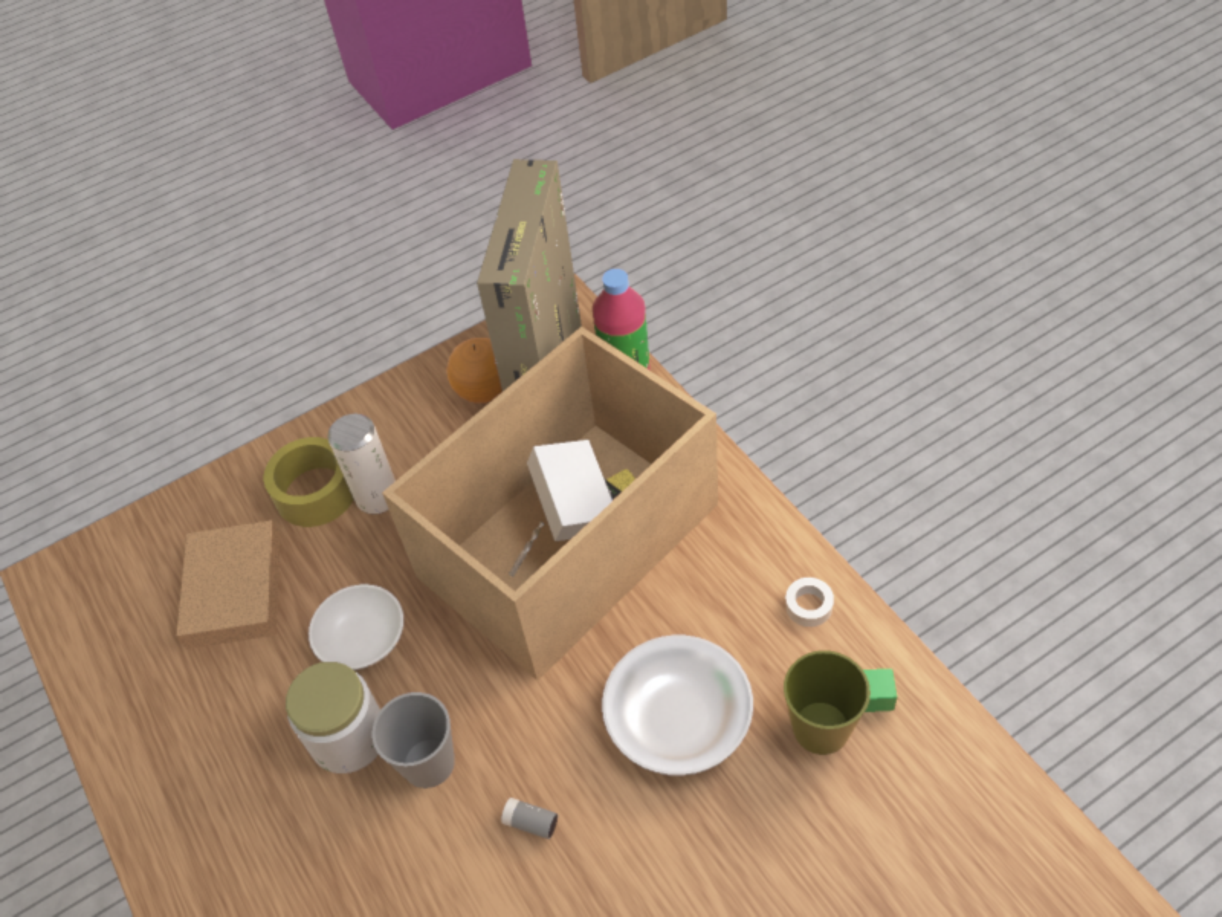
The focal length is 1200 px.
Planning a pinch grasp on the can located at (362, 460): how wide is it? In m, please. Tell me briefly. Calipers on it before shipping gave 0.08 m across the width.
0.08 m wide.
